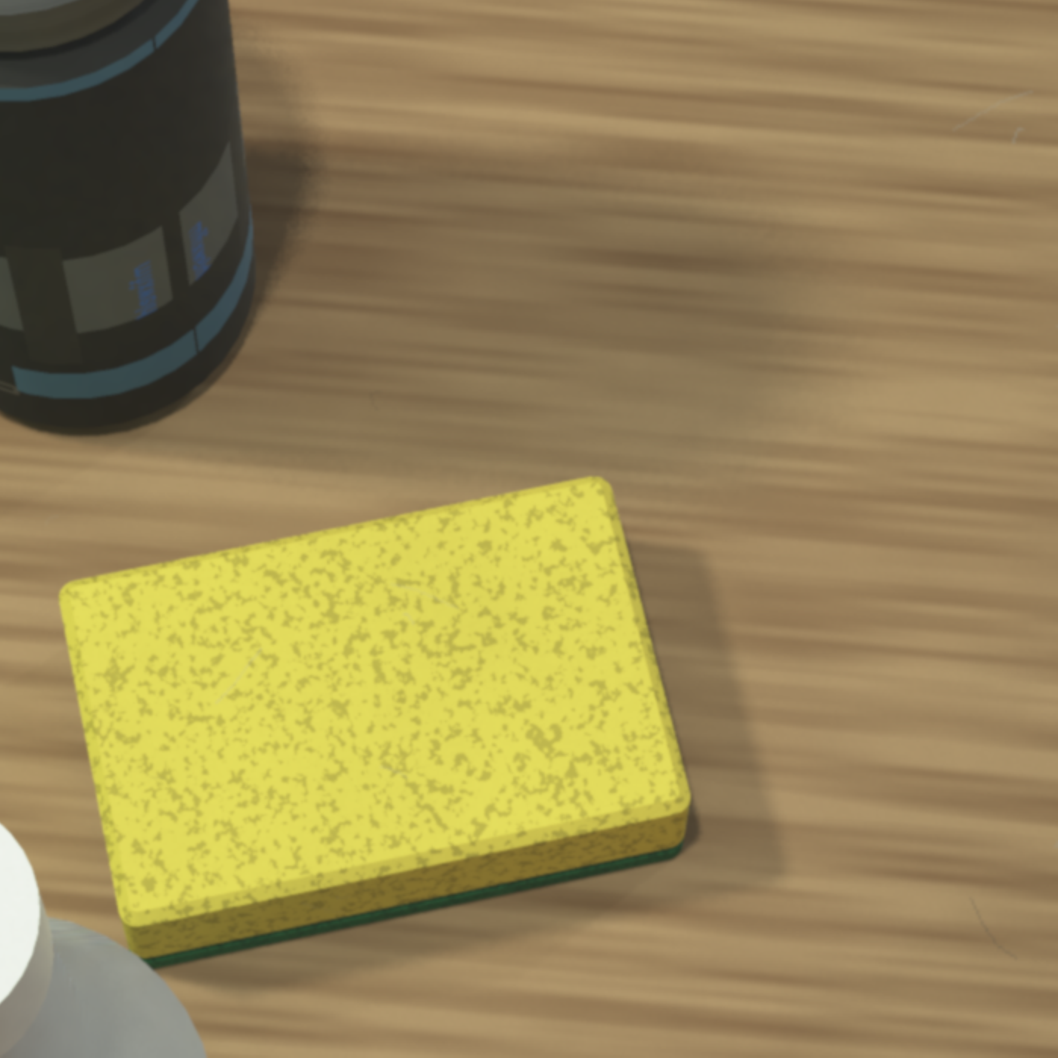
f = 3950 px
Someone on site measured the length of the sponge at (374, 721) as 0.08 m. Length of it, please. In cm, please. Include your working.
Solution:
Physical size = 8.0 cm, as given
There's nothing to calculate: the length is 8.0 cm.
